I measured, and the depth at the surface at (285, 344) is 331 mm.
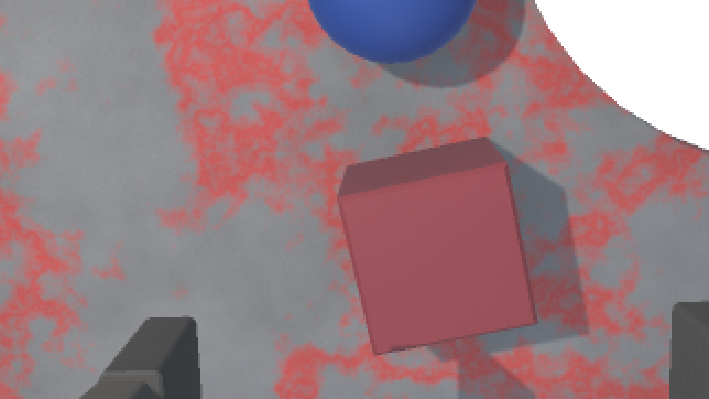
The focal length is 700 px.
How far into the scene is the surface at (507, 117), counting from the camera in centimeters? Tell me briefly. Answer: Depth: 30 centimetres.
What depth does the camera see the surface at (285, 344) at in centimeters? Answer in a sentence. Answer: It's 33.1 centimetres, as stated.
